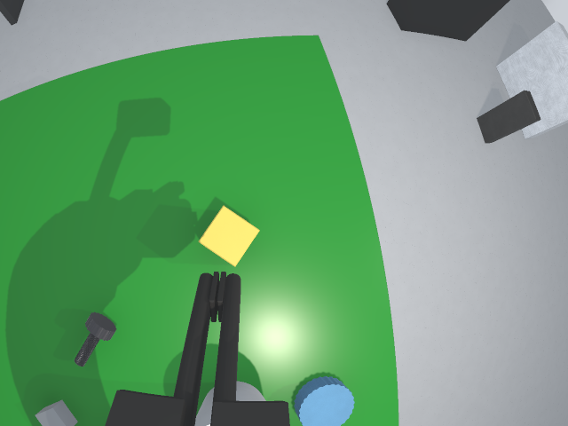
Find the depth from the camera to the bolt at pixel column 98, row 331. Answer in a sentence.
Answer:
Its depth is about 21.3 centimeters.
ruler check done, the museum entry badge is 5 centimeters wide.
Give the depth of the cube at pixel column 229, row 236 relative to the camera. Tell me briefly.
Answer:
Somewhere near 24.1 centimeters.
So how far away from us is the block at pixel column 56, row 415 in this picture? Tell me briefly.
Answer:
Somewhere near 19.1 centimeters.
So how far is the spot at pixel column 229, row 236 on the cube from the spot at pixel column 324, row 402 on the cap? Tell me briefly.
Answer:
Somewhere around 18.8 centimeters.
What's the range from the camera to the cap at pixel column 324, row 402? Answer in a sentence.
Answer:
That's 25.1 centimeters.
